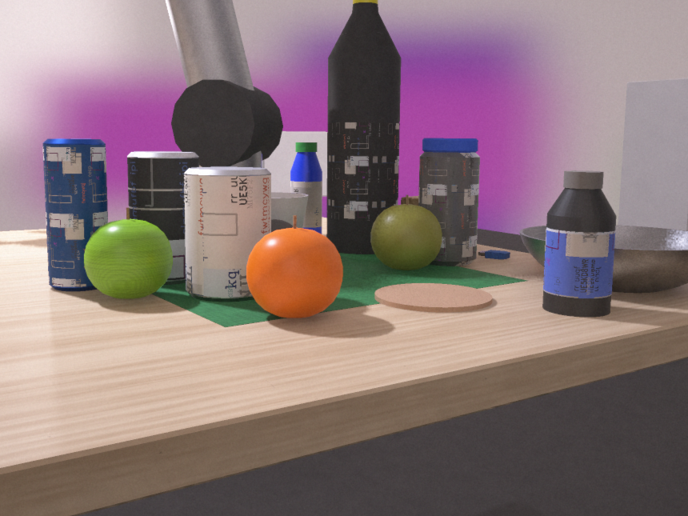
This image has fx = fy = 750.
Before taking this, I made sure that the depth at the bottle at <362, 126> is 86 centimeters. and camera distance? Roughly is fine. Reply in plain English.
The camera is 86 centimeters from the bottle at <362, 126>.
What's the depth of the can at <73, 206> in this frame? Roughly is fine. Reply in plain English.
The depth is 64 centimeters.
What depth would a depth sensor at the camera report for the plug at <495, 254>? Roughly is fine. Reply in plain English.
86 centimeters.
